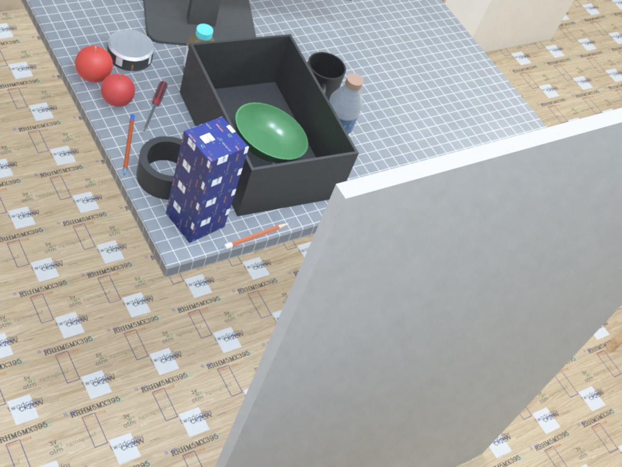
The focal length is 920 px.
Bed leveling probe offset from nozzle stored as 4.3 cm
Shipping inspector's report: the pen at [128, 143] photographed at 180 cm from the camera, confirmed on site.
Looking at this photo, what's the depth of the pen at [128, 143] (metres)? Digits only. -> 1.8
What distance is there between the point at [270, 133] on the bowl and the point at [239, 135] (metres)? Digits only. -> 0.12
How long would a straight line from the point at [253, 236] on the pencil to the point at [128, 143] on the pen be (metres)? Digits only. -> 0.31
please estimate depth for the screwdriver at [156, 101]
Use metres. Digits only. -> 1.88
